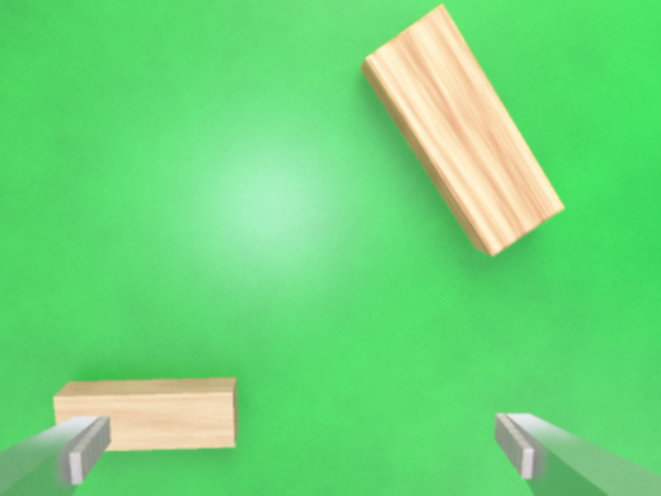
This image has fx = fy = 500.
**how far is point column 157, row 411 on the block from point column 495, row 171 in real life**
The vector from point column 157, row 411 on the block to point column 495, row 171 has a length of 14.7 cm.

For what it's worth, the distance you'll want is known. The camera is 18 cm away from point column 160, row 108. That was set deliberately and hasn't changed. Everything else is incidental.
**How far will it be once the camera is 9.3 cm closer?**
It works out to 8.7 cm.

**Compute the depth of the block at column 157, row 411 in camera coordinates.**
The block at column 157, row 411 sits 18.6 cm from the camera.

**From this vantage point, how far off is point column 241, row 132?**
The camera sees point column 241, row 132 at a depth of 18.3 cm.

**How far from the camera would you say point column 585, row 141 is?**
Along the camera's viewing axis, point column 585, row 141 is 19.2 cm out.

